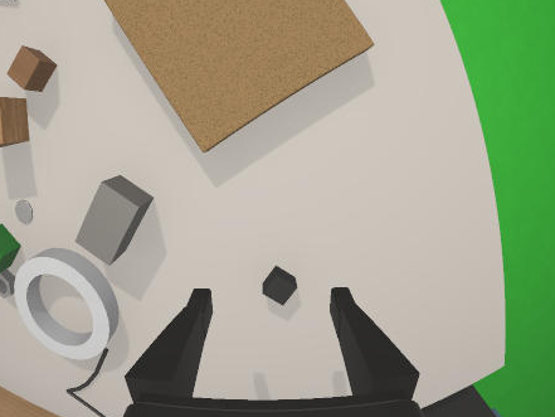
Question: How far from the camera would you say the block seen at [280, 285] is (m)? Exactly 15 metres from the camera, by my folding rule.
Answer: I think there's been a mix-up: it looks like 0.257 metres, not 15 metres.

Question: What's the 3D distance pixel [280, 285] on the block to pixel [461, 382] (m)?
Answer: 0.268 metres

